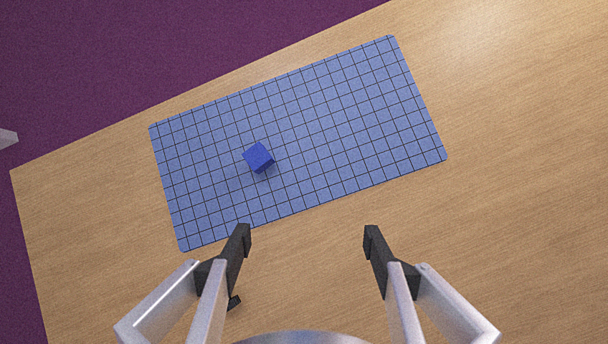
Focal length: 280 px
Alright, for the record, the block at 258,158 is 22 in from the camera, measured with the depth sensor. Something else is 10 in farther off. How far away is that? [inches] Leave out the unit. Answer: 32
